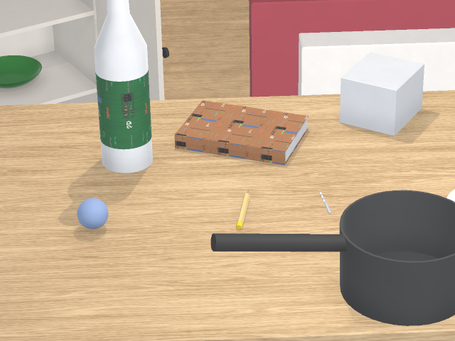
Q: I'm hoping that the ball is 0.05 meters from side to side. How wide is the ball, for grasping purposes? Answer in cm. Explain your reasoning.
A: Distance ~ 189.5 cm
Edge pixels: (77, 213), (107, 213)
Apparent size = 107 - 77 = 30 px
Focal length ~ 1390 px
Actual size = distance * apparent size / focal length = 189.5 * 30 / 1390 = 4.1 cm
